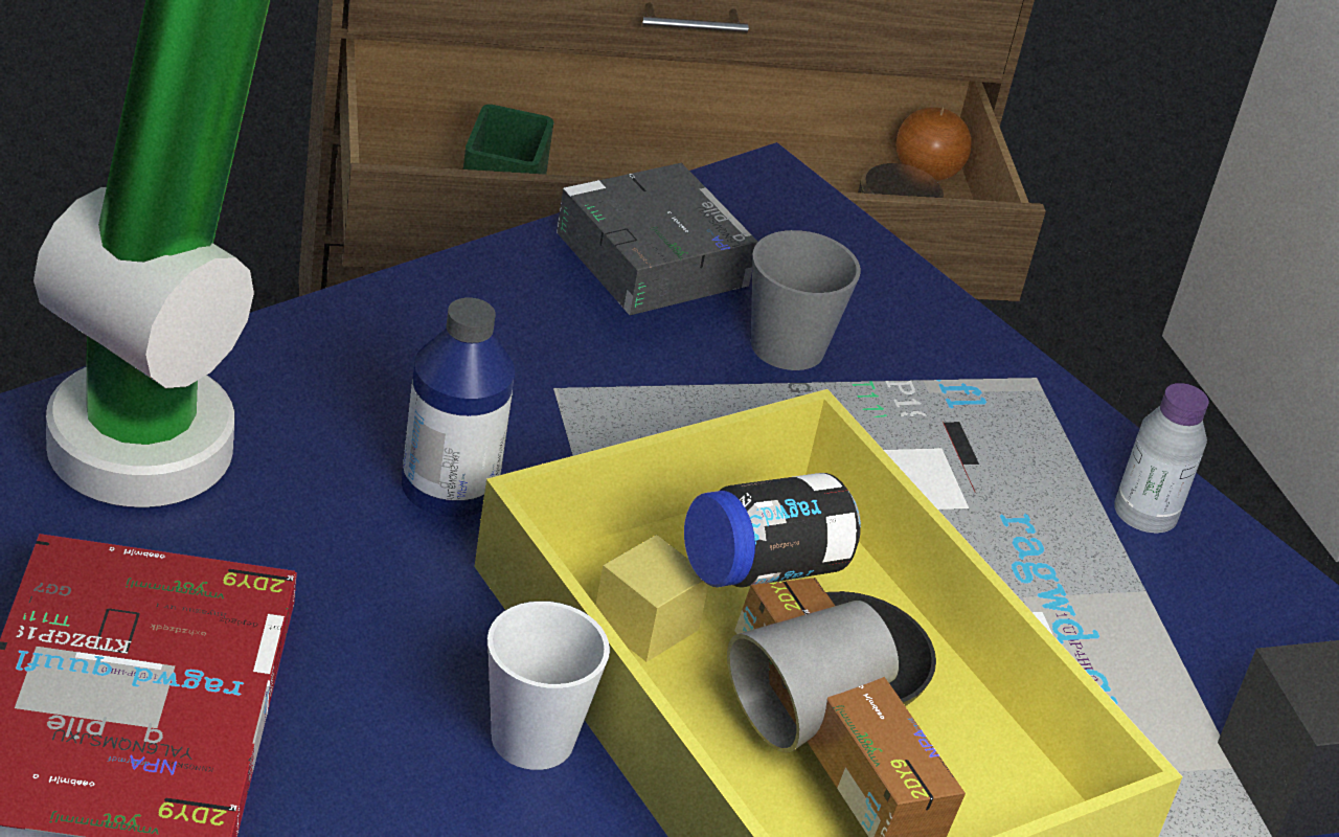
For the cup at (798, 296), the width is 0.2ft.
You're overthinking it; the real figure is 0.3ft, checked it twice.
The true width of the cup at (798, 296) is 0.3ft.
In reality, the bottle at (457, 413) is 0.3ft wide.
